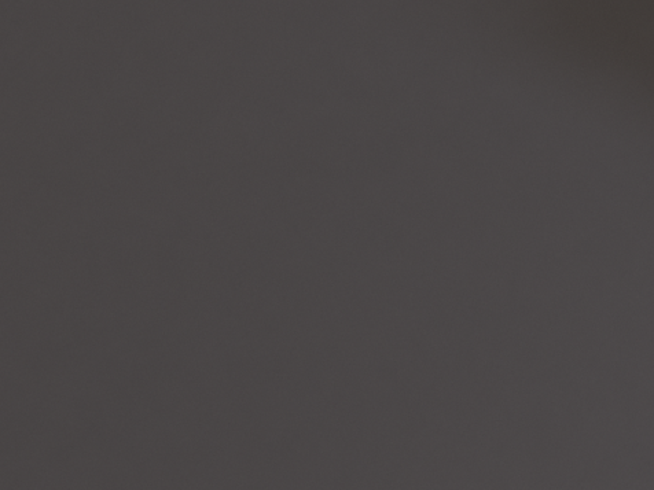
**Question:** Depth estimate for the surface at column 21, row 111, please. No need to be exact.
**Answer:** 96 centimeters

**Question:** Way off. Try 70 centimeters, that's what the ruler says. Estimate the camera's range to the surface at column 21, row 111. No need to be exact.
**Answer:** 70 centimeters

